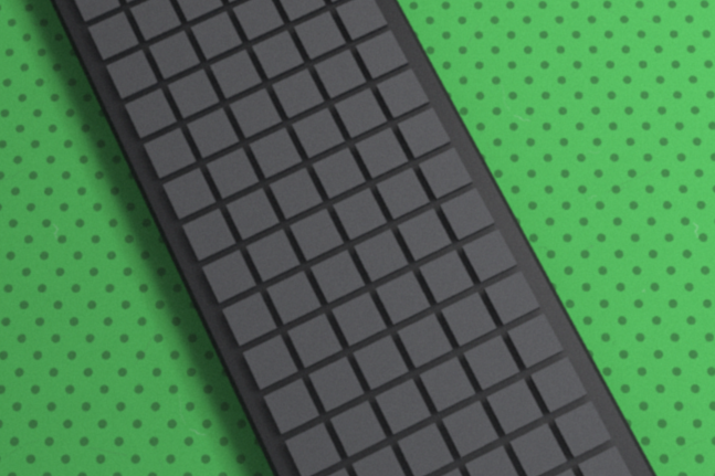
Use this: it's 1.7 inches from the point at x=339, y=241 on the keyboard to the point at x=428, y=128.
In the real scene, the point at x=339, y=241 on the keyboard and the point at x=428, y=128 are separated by 1.7 inches, point to point.
